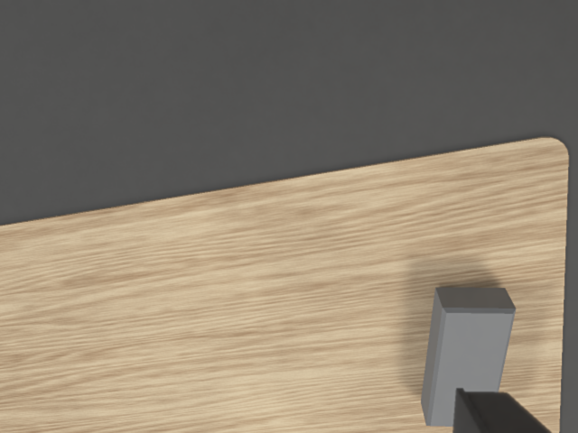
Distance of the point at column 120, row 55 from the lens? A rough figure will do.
The depth is 20 centimeters.
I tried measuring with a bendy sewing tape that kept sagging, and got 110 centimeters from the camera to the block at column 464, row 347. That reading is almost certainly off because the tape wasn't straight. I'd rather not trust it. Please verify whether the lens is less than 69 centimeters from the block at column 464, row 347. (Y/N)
Y
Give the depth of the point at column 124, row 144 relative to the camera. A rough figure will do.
Somewhere near 22 centimeters.
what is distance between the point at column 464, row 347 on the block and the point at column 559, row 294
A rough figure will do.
Close to 5 centimeters.
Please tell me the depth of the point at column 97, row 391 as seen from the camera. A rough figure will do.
I'd say 28 centimeters.
